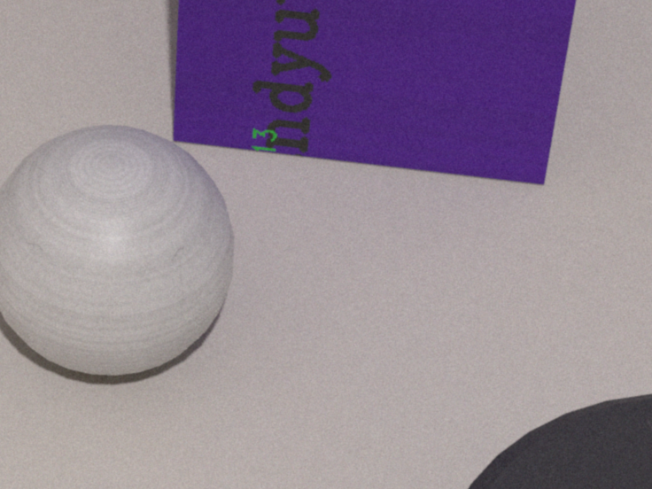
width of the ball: 42 millimeters
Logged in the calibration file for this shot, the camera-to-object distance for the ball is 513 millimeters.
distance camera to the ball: 513 millimeters
